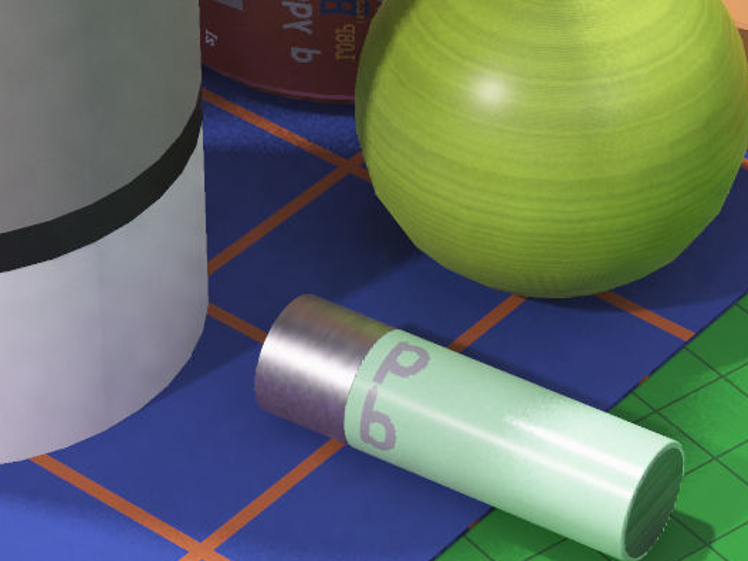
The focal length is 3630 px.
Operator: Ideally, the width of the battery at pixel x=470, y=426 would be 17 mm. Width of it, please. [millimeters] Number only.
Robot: 20
